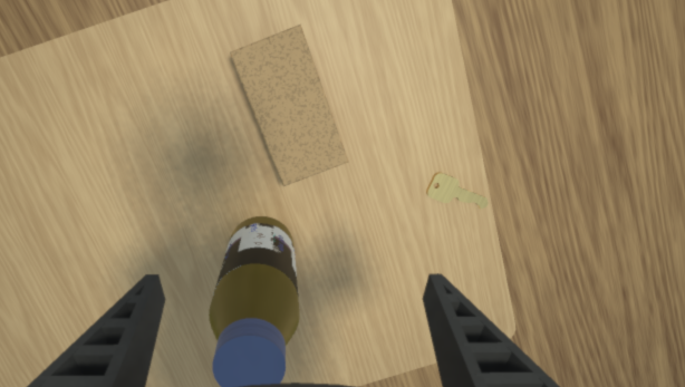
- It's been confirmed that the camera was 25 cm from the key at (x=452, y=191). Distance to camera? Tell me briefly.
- It's 25 cm away.
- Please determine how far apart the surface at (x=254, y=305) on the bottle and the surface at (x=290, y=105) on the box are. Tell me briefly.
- I get 9.6 cm.
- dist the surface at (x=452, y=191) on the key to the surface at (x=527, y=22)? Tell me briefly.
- 9.2 cm
